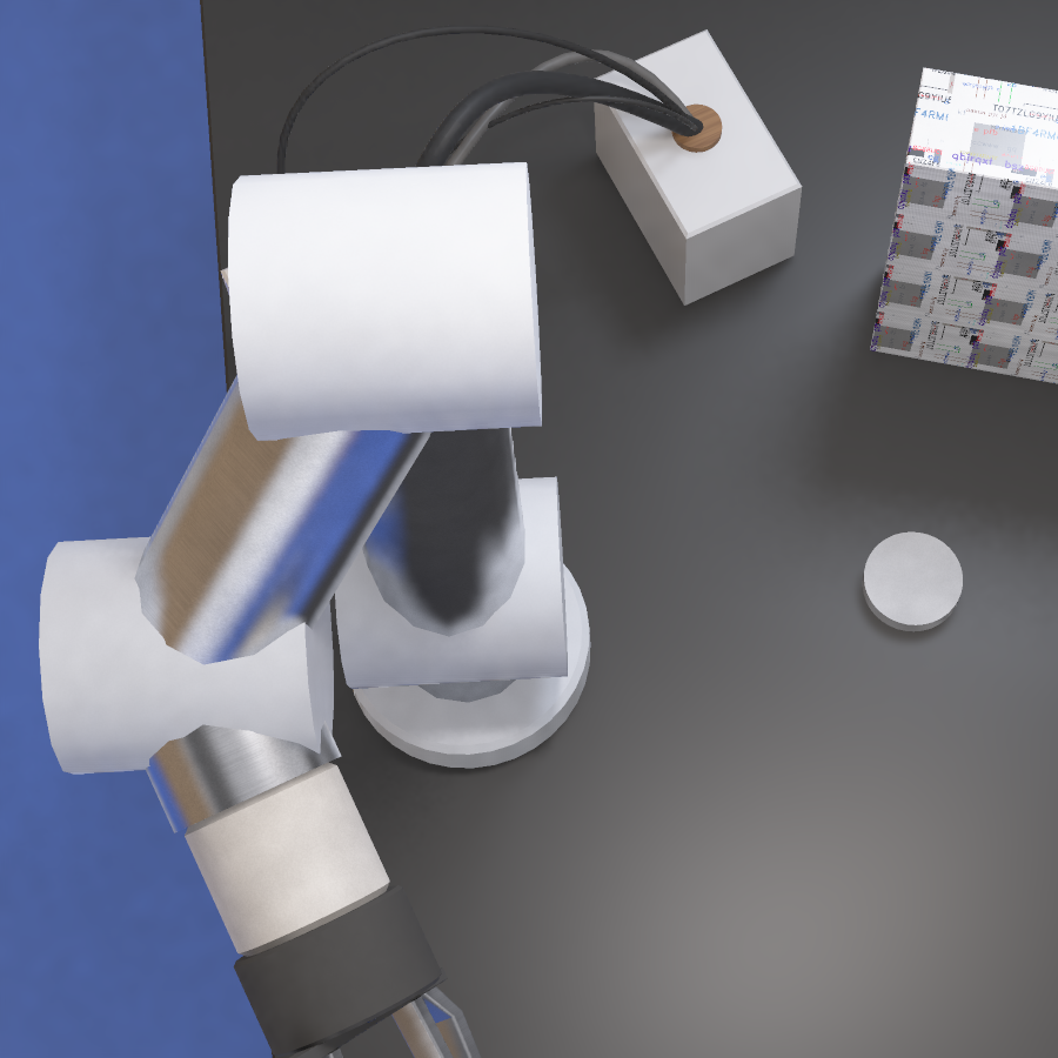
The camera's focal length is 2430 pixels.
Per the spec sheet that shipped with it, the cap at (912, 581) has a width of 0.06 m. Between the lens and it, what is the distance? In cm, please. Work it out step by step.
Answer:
Actual span = 6.0 cm, as given
Edge pixels: (863, 581), (962, 581)
Span in the image = 962 − 863 = 99 px
Depth = focal length × actual span ÷ span in the image = 2430 × 6.0 ÷ 99 = 147.3 cm
